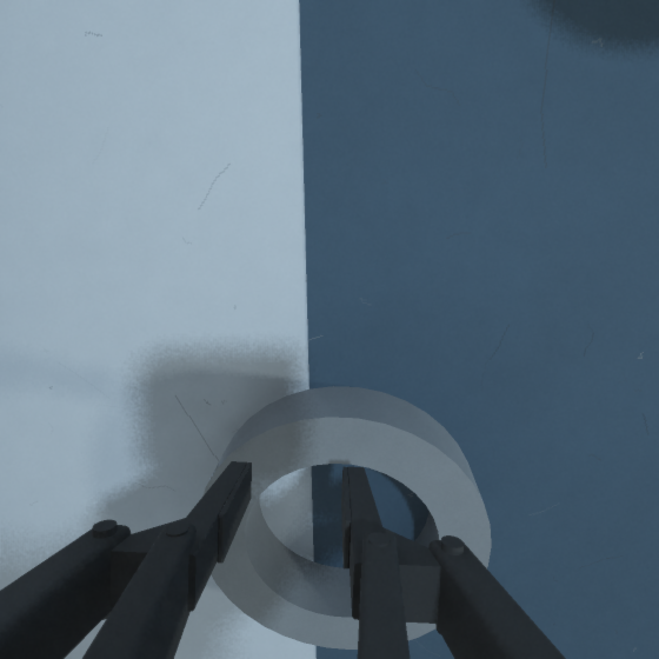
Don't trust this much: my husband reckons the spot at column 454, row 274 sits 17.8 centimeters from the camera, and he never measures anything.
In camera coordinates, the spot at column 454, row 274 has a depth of 15 centimeters.
